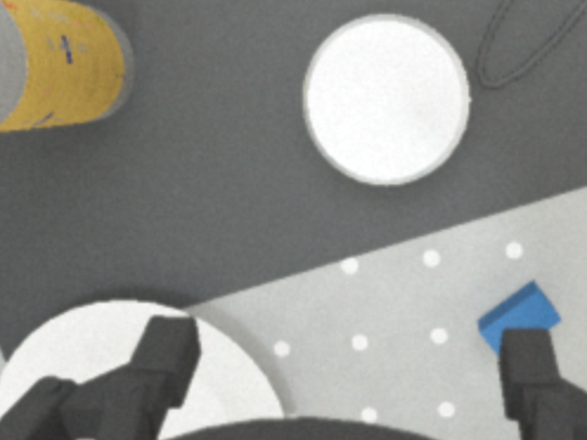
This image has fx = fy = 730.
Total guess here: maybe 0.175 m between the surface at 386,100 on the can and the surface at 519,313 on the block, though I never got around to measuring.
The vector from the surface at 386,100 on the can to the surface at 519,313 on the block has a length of 0.137 m.
